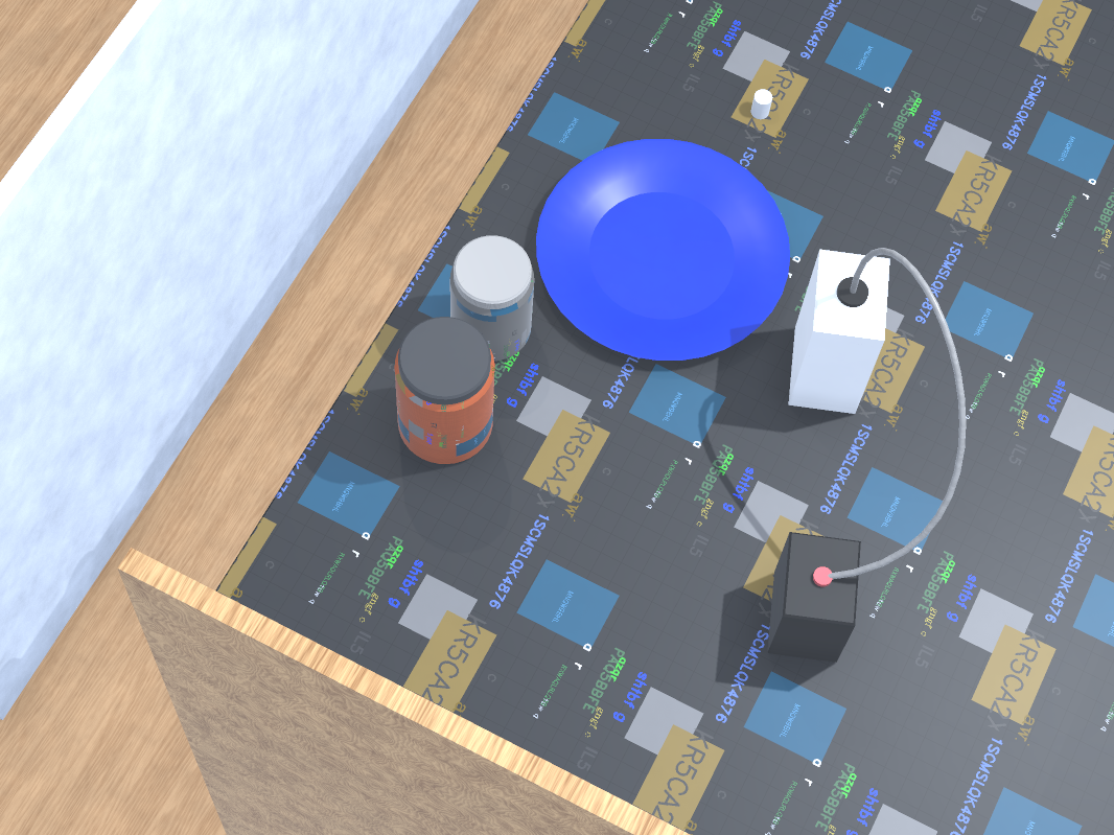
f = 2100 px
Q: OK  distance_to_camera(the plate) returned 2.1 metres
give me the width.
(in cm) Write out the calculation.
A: Depth = 210.0 cm (as stated)
Edges: (536, 249), (789, 249)
Size in pixels = 789 - 536 = 253 px
True size = depth × size in pixels / focal length = 210.0 × 253 / 2100 = 25.3 cm
